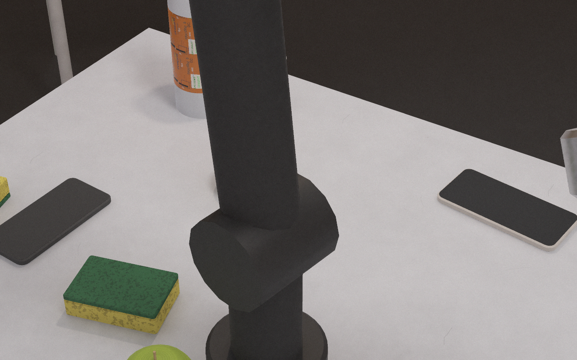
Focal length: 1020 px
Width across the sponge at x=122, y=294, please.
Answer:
71mm
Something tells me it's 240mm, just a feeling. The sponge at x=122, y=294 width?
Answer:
71mm
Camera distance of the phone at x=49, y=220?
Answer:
1166mm
